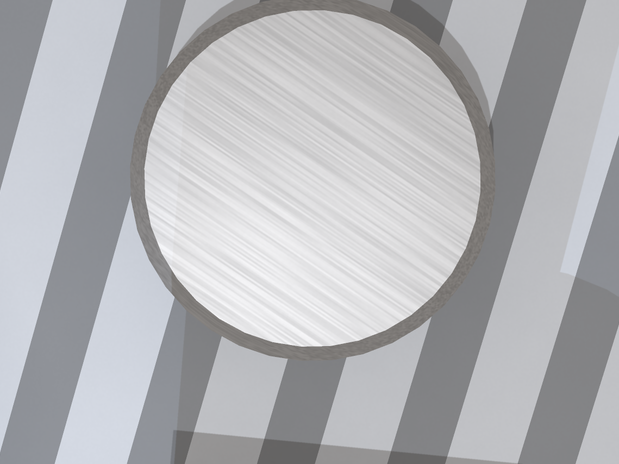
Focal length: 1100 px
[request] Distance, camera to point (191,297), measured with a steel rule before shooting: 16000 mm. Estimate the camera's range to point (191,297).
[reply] Roughly 254 mm. The 16000 mm figure must have the wrong number or unit.
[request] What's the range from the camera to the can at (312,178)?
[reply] 251 mm
